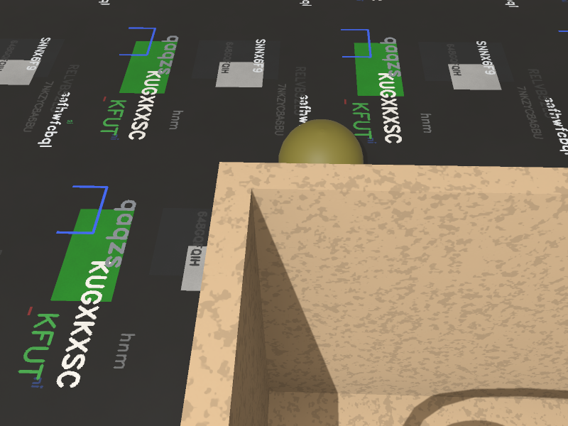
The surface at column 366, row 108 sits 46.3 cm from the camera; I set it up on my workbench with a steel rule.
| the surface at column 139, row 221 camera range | 39.4 cm |
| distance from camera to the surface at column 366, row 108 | 46.3 cm |
